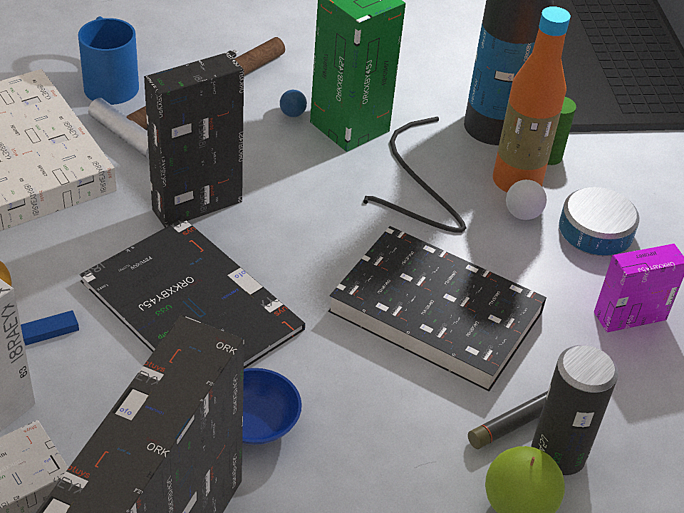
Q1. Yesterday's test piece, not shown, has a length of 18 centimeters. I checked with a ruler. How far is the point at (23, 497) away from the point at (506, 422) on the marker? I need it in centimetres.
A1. 45.3 centimeters

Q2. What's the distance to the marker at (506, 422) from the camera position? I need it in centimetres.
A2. 112.1 centimeters

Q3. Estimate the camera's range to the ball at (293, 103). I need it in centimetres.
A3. 143.5 centimeters

